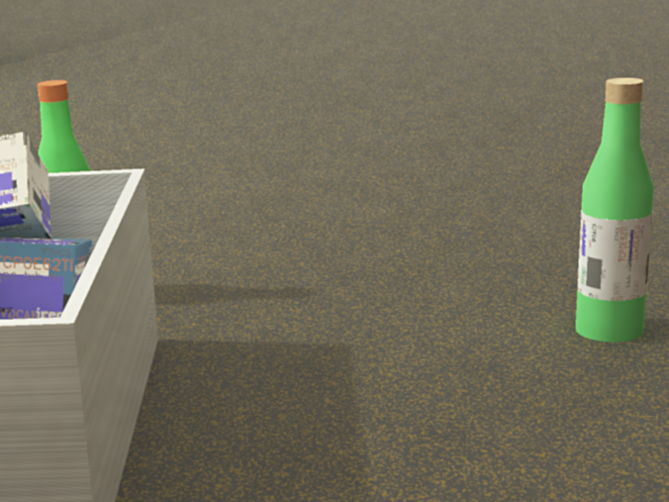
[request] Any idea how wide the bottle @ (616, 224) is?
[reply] Approx. 58 millimetres.
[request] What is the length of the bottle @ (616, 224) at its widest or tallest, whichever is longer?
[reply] Approx. 235 millimetres.
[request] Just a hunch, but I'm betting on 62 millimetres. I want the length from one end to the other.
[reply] Approx. 235 millimetres.
